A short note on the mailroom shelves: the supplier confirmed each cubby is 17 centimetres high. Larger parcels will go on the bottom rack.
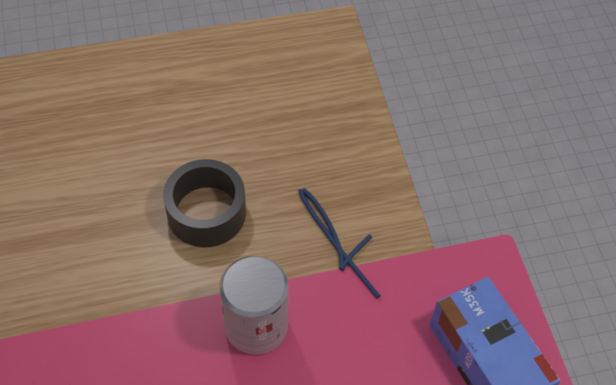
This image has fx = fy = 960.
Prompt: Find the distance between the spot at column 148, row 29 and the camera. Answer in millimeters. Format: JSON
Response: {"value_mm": 2326}

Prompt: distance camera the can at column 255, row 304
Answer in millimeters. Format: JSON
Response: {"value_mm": 1021}

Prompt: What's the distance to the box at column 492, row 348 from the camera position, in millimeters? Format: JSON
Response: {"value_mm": 1046}

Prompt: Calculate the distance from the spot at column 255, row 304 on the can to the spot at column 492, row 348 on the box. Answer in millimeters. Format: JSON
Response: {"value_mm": 264}

